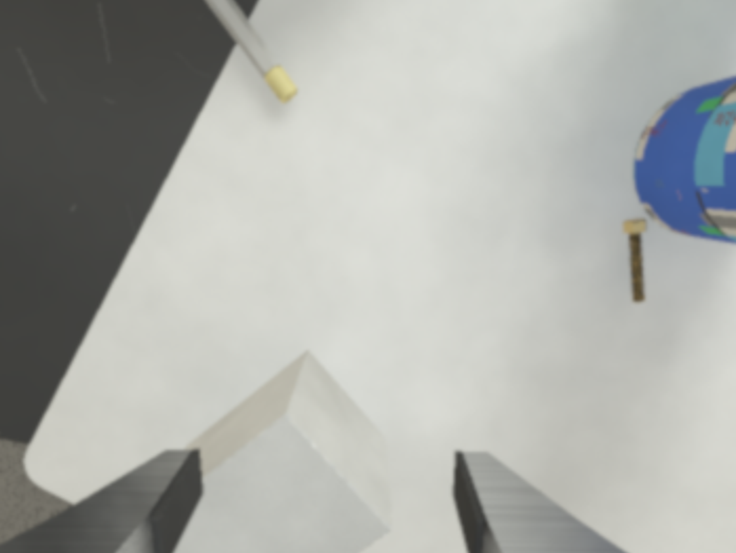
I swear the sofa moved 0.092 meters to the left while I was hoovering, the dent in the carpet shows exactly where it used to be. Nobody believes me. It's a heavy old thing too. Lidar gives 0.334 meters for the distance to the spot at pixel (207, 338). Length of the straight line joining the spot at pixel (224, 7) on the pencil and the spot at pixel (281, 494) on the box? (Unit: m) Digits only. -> 0.243
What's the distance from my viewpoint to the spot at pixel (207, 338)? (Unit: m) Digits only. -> 0.334
